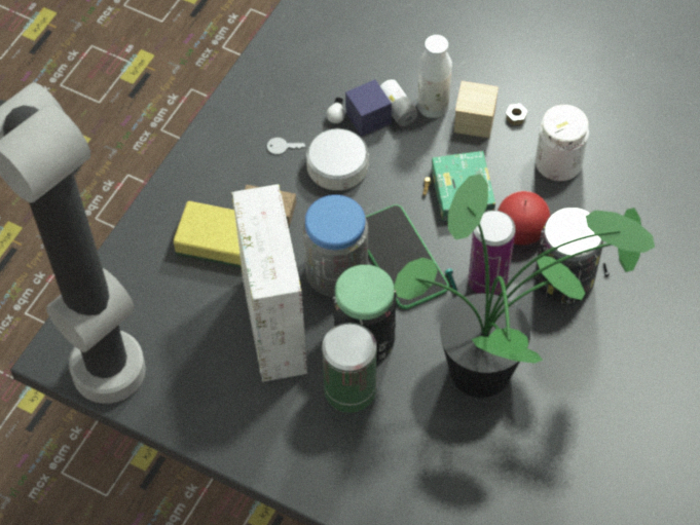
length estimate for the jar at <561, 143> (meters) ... 0.11
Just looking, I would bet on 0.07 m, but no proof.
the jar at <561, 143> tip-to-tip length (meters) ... 0.11
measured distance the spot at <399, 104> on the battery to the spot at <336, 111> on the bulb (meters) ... 0.09
